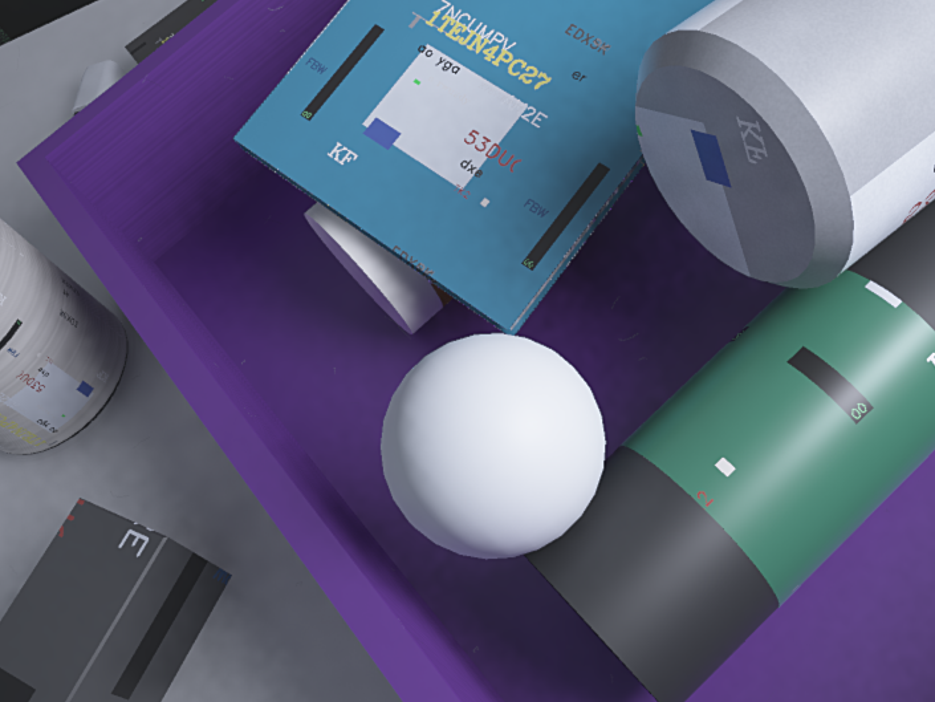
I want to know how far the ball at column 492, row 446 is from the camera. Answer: 221 millimeters.
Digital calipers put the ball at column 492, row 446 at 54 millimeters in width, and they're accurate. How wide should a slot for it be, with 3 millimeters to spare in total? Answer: 57 millimeters.
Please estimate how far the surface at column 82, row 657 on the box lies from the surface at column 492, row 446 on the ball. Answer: 169 millimeters.
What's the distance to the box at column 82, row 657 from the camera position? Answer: 303 millimeters.
